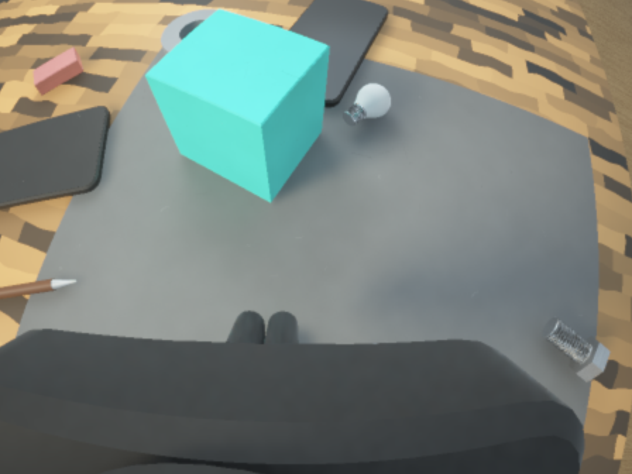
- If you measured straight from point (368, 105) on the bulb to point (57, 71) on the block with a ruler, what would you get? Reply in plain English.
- A string stretched from point (368, 105) on the bulb to point (57, 71) on the block would measure 0.269 m.
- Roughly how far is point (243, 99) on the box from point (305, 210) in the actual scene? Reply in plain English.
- In the real scene, point (243, 99) on the box and point (305, 210) are separated by 0.088 m, point to point.
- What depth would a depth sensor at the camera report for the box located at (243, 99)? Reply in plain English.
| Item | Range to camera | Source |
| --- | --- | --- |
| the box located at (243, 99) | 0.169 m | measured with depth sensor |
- The depth at the box located at (243, 99) is 0.169 m.
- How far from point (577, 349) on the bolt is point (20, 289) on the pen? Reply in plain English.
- Straight-line distance, point (20, 289) on the pen to point (577, 349) on the bolt: 0.363 m.
